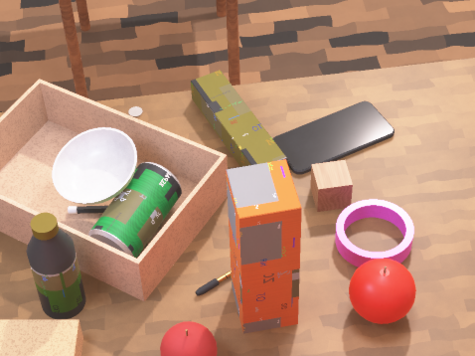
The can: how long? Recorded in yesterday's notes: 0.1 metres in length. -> 0.1 metres
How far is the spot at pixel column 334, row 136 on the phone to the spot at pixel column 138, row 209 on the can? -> approx. 0.26 metres
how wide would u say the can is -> approx. 0.05 metres
